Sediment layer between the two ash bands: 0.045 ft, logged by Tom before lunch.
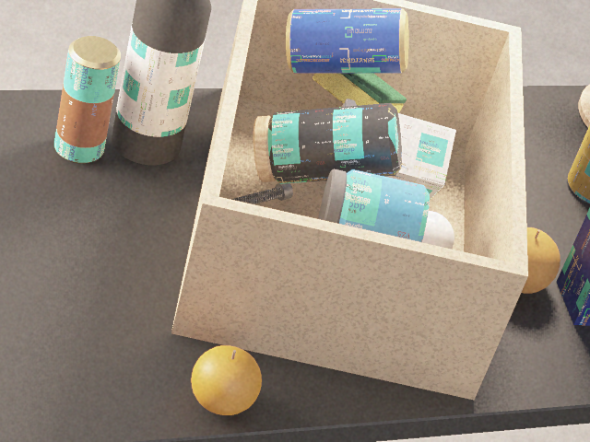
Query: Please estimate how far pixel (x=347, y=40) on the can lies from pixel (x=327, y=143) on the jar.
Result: About 0.4 ft
